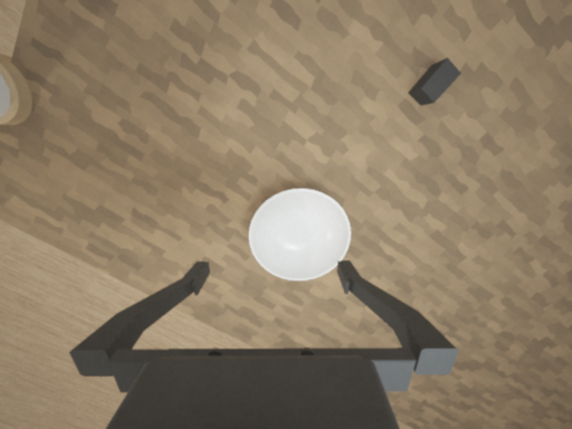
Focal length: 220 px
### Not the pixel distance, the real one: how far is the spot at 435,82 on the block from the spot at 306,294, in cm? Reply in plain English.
38cm

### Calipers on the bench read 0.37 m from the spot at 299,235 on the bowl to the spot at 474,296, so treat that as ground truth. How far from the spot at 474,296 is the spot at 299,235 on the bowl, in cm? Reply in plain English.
I get 37cm.

